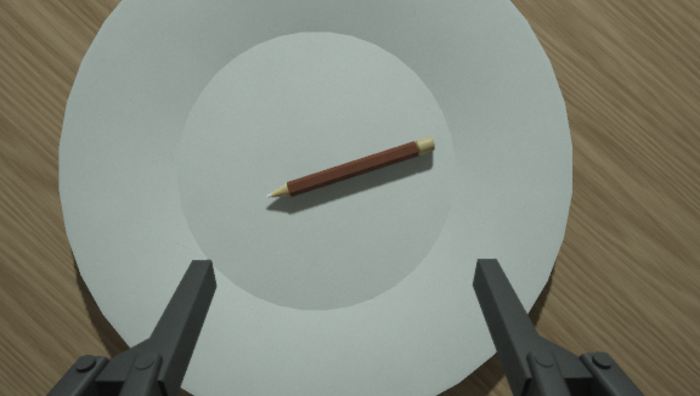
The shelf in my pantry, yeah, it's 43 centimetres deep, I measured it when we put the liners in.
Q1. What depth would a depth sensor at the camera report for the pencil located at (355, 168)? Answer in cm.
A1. It's about 21.9 centimetres away.

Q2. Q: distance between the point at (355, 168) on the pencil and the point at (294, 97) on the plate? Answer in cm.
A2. It's about 4.9 centimetres.

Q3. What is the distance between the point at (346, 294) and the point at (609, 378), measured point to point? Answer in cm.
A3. Roughly 13.4 centimetres in a straight line.

